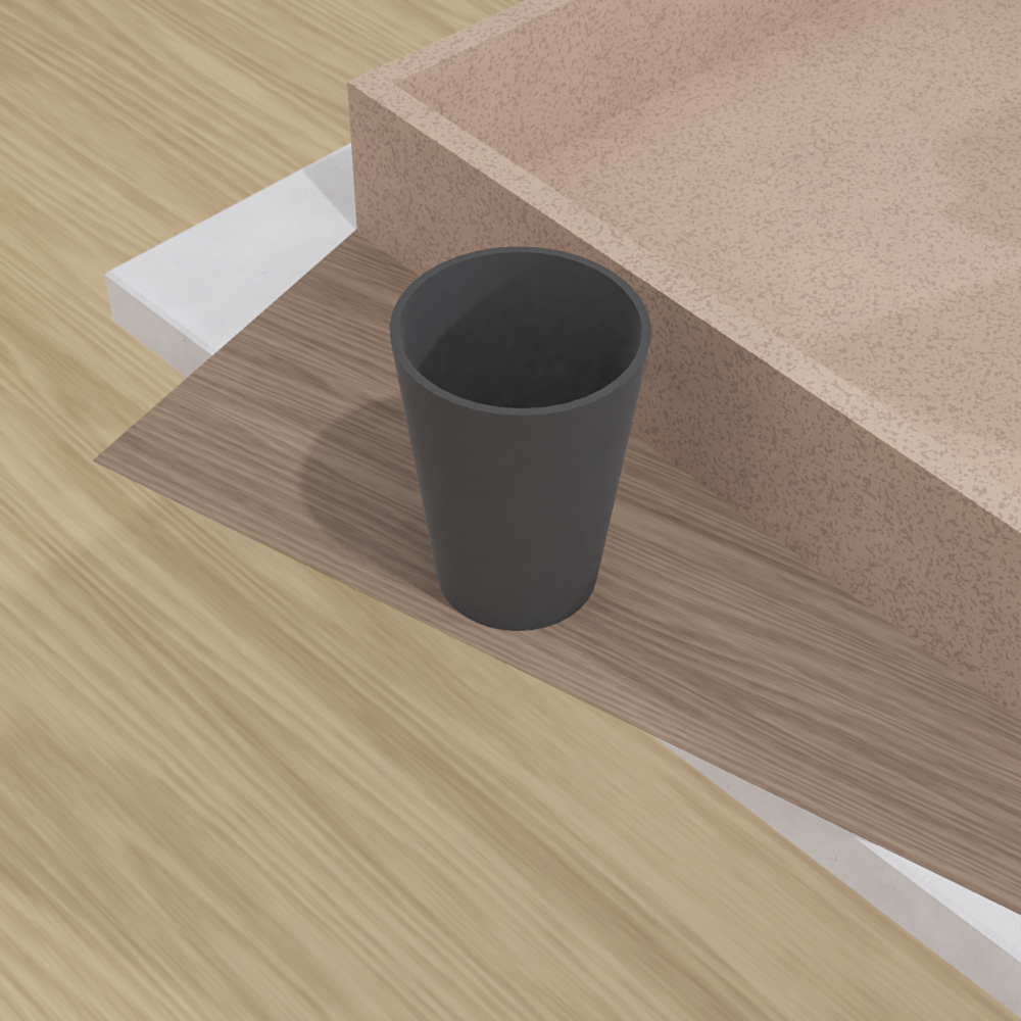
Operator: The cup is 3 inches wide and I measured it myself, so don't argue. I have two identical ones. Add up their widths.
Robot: 6 inches.
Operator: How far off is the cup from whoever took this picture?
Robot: 23 inches.
